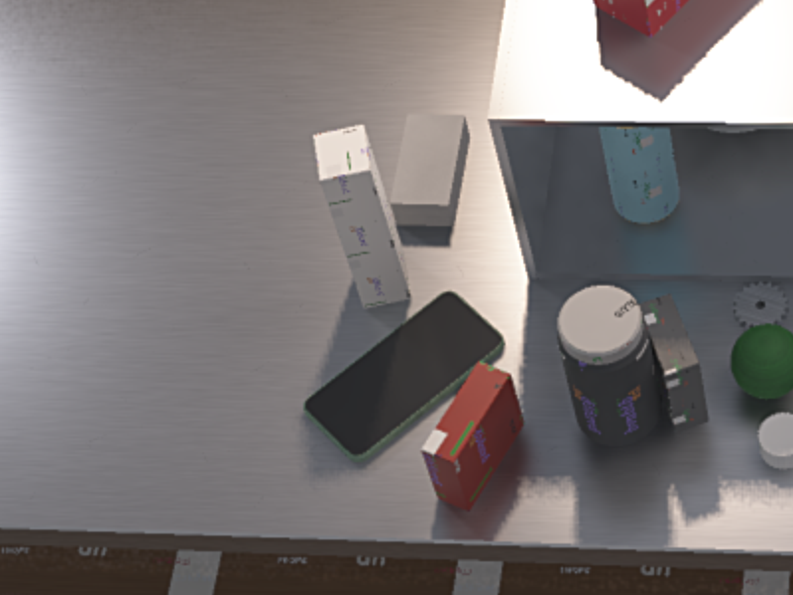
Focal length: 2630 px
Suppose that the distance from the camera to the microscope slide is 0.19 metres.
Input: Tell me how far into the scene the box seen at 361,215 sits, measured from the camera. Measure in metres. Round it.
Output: 2 metres.
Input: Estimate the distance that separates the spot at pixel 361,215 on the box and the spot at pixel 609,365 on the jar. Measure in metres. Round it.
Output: 0.2 metres.
